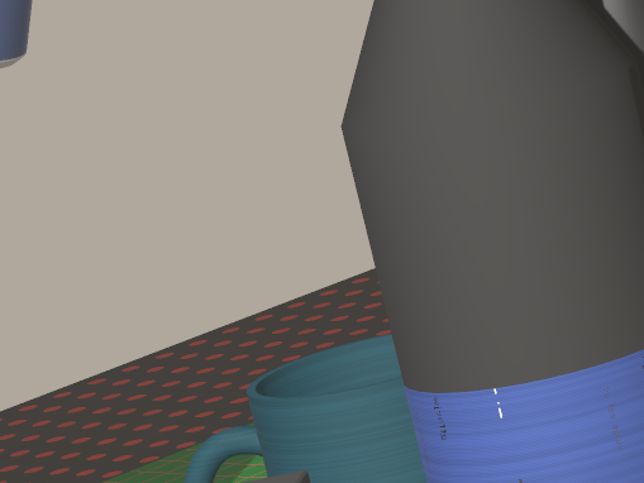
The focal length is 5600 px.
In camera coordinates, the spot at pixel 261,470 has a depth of 232 centimeters.
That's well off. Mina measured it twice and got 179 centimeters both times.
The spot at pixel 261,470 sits 179 centimeters from the camera.
